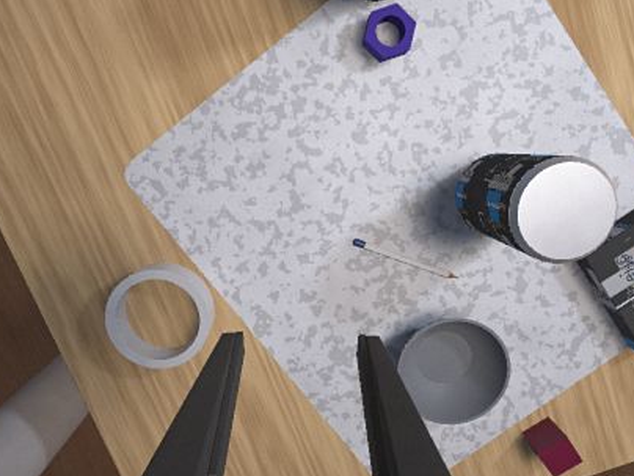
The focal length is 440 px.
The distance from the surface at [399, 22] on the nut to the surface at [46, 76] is 0.307 m.
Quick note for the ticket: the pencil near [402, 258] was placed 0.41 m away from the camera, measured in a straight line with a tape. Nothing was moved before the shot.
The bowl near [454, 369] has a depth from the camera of 0.439 m.
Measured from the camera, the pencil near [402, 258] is 0.41 m away.
